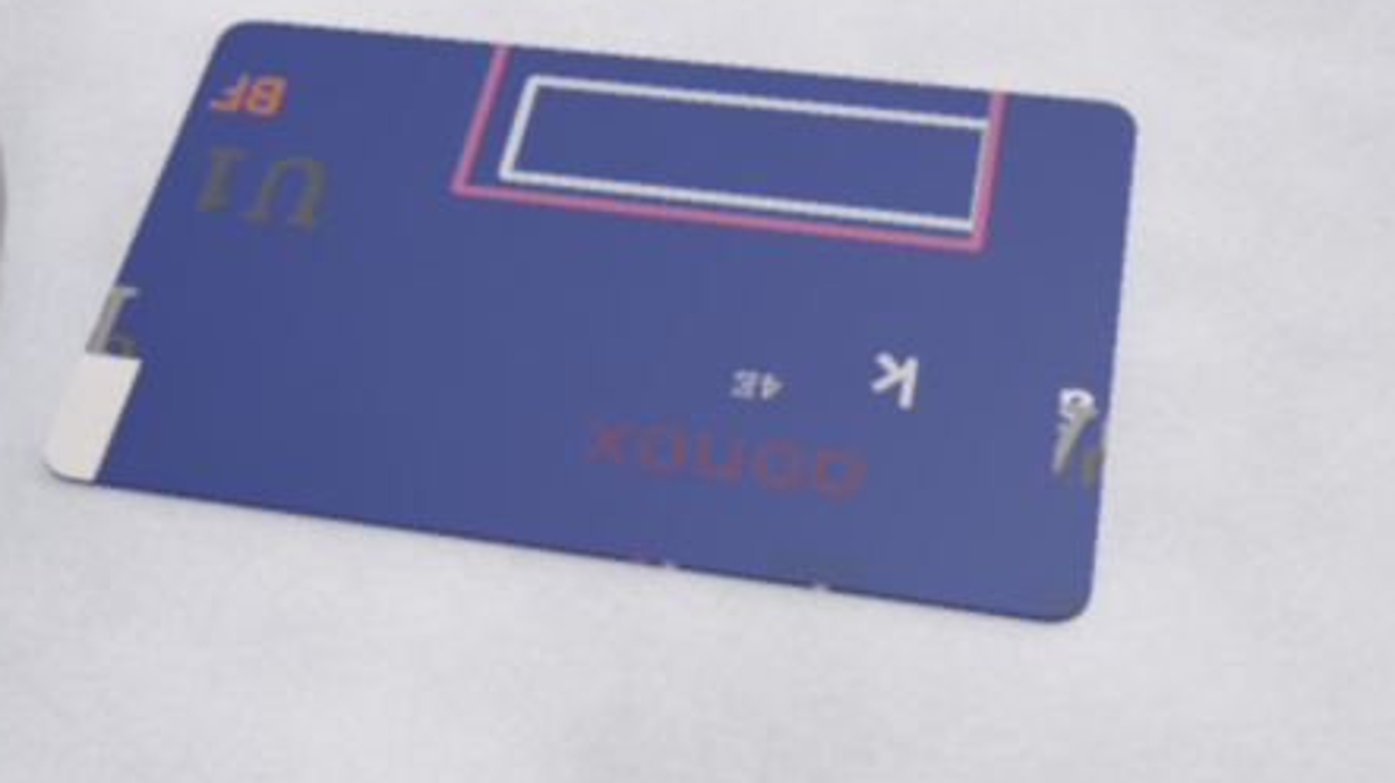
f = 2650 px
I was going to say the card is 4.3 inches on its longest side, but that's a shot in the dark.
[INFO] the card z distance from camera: 8.9 inches
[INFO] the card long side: 3.4 inches
